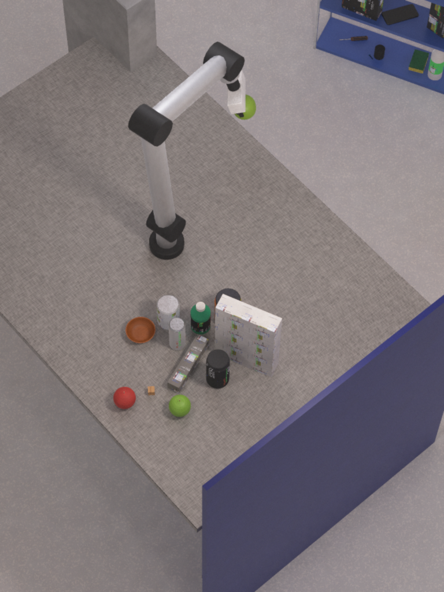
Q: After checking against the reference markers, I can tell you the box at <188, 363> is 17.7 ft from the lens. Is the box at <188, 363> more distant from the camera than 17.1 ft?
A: Yes
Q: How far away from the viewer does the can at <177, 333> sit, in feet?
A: The distance between the lens and the can at <177, 333> is 17.6 ft.
